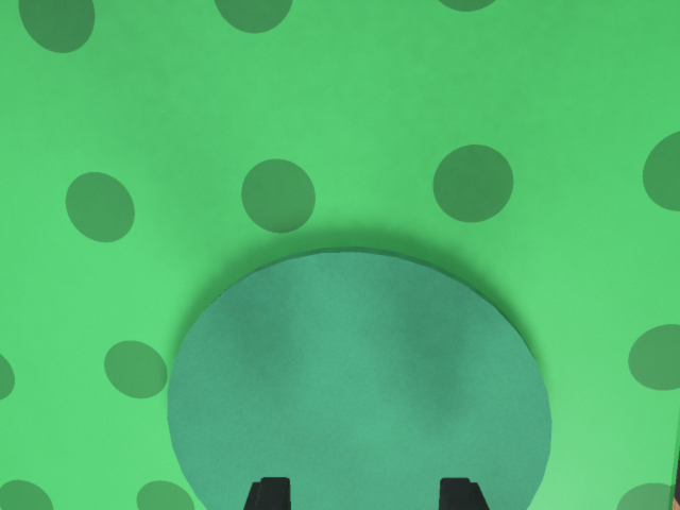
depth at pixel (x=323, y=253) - 0.119 m
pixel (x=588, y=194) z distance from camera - 0.113 m
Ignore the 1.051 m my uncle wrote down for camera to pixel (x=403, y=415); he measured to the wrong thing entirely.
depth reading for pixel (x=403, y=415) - 0.129 m
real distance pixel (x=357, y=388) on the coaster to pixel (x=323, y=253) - 0.033 m
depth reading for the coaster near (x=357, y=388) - 0.128 m
